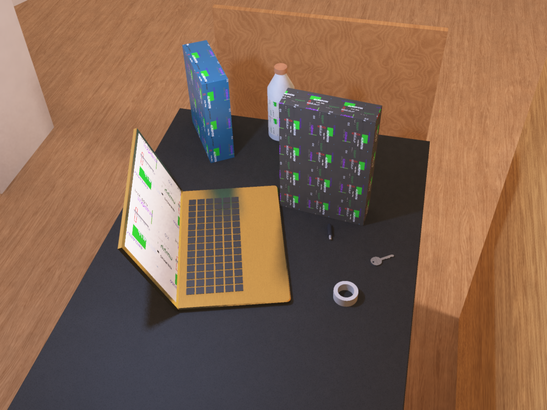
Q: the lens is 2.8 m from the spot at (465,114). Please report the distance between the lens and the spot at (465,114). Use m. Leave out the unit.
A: 2.8
